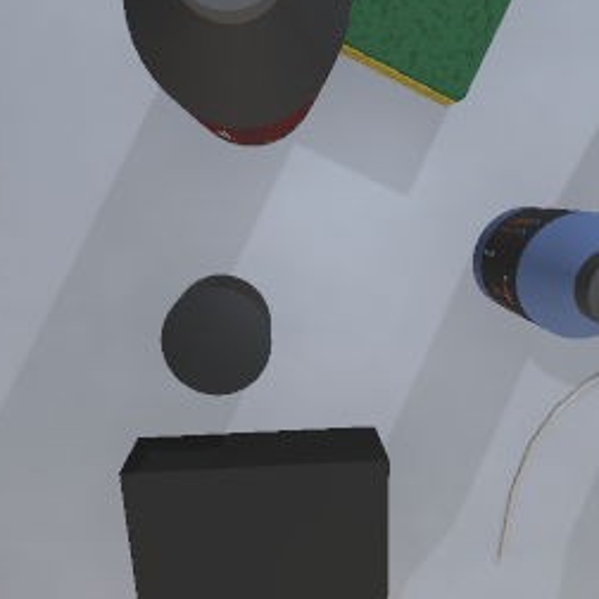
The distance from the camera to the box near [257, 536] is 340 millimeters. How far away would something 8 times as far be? 2720 millimeters
